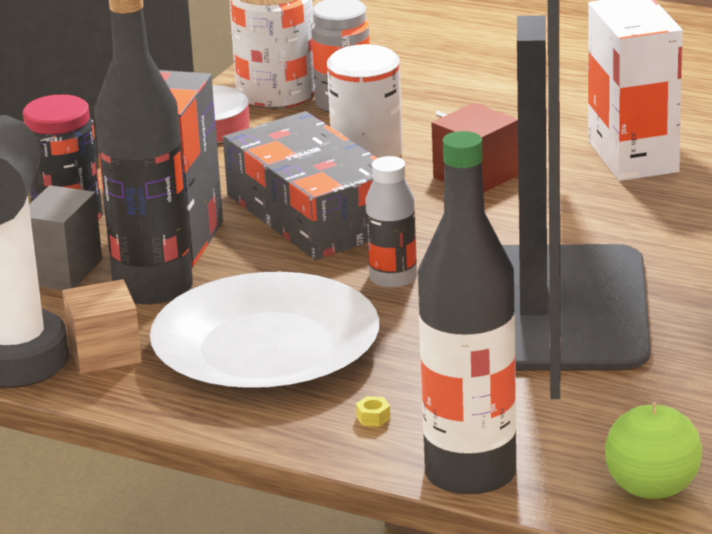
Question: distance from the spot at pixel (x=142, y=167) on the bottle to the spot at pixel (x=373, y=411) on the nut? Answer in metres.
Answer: The 3D distance between the spot at pixel (x=142, y=167) on the bottle and the spot at pixel (x=373, y=411) on the nut comes to 0.33 m.

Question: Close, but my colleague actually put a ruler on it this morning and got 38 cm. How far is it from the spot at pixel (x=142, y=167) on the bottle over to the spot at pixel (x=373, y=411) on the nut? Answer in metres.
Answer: The segment joining the spot at pixel (x=142, y=167) on the bottle and the spot at pixel (x=373, y=411) on the nut has a length of 0.38 m.

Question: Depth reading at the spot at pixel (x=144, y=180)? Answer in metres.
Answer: The z-distance from the camera to the spot at pixel (x=144, y=180) is 2.54 m.

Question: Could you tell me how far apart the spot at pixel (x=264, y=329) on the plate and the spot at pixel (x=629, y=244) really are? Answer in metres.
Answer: The straight-line distance between the spot at pixel (x=264, y=329) on the plate and the spot at pixel (x=629, y=244) is 0.43 m.

